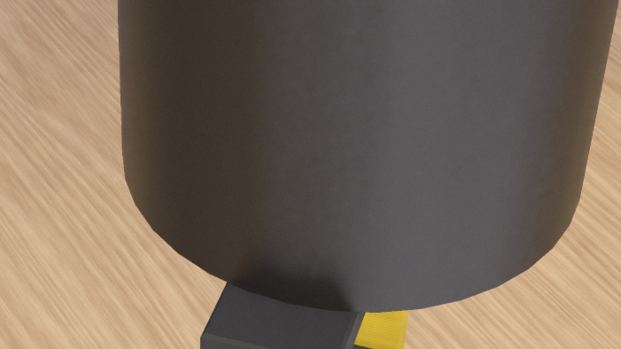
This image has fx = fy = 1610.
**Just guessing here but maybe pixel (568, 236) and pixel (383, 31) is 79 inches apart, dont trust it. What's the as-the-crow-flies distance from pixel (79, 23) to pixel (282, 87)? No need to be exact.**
79 inches

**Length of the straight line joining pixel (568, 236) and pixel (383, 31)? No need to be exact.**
67 inches

